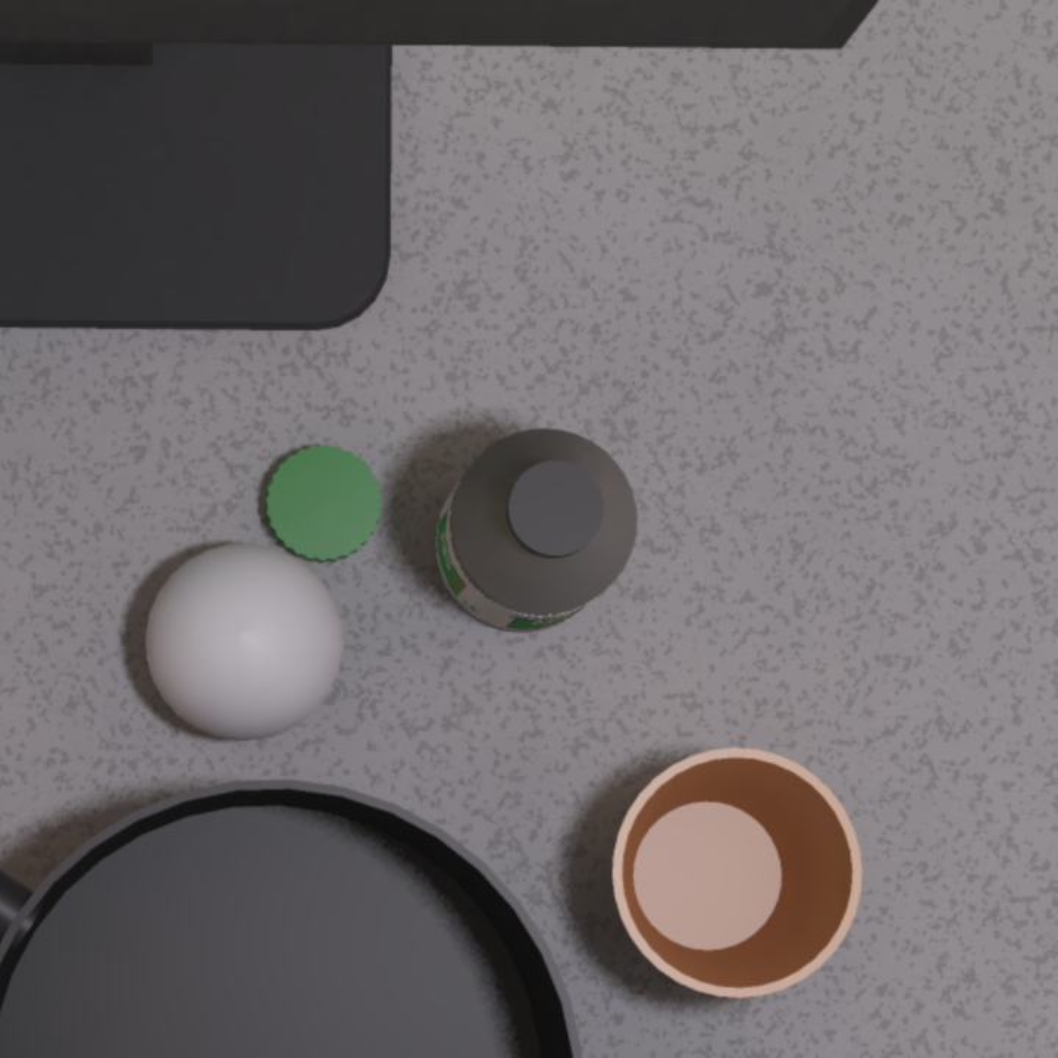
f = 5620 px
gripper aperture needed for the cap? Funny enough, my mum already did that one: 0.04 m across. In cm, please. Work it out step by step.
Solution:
True size = 4.0 cm (your figure)
So the width is 4.0 cm.
